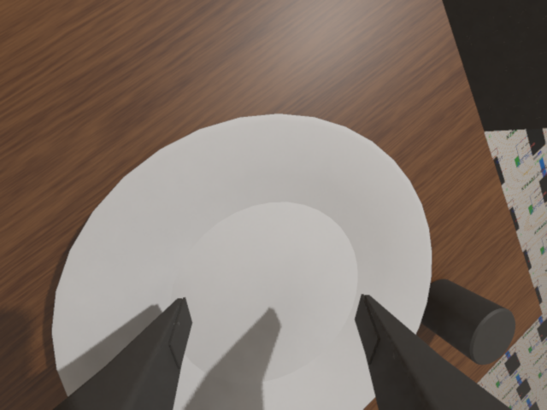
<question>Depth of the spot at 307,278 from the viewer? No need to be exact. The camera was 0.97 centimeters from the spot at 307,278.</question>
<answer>That 0.97 centimeters doesn't fit this picture. I'd estimate 15 centimeters.</answer>
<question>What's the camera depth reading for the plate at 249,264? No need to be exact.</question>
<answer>14 centimeters</answer>
